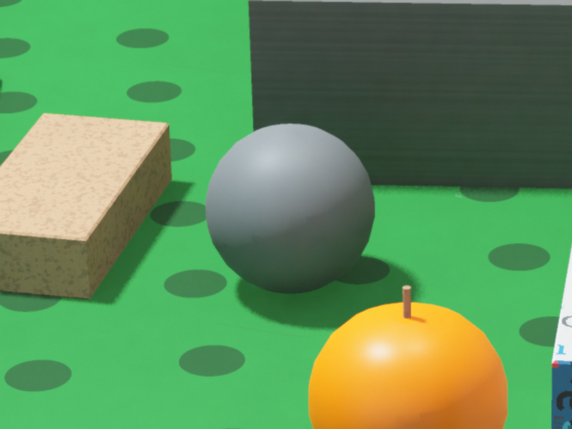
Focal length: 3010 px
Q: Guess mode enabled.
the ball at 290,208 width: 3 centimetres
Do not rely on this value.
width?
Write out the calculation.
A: Depth ≈ 105.1 cm
Edges: (215, 171), (365, 246)
Size in pixels = √((365 − 215)² + (246 − 171)²) = 168 px
Real size = depth × size in pixels ÷ focal length = 105.1 × 168 ÷ 3010 = 5.9 cm
